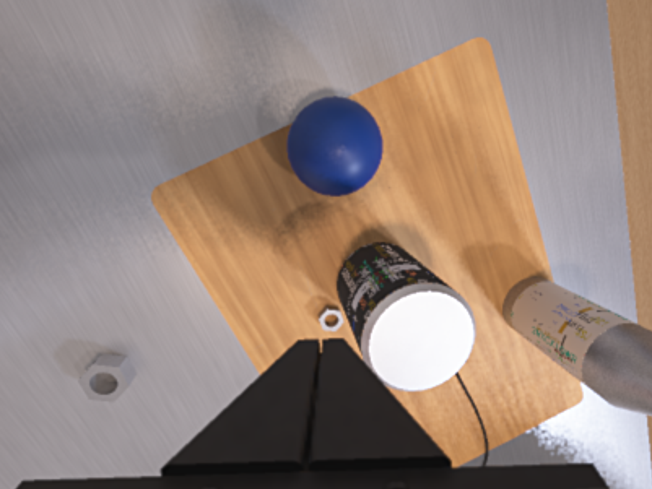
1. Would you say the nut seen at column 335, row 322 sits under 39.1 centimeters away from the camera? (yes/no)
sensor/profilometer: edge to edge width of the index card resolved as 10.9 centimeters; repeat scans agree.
yes
